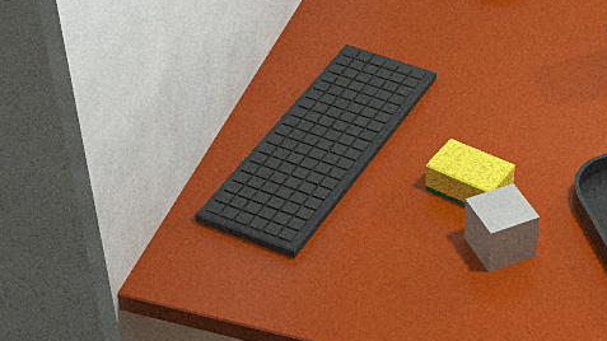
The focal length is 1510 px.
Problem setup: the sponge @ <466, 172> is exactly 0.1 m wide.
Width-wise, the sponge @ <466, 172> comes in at 0.1 m.
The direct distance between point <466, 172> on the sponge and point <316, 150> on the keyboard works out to 0.22 m.
